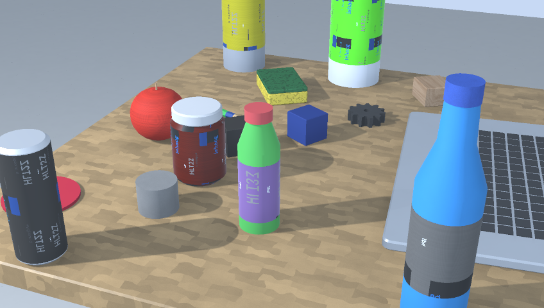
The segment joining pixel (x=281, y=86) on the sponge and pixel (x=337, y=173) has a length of 249 mm.
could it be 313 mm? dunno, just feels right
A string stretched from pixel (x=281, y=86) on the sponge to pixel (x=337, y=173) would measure 249 mm.
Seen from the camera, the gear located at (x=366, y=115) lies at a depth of 989 mm.
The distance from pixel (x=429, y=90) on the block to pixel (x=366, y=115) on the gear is 126 mm.
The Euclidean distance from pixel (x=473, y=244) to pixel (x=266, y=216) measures 241 mm.
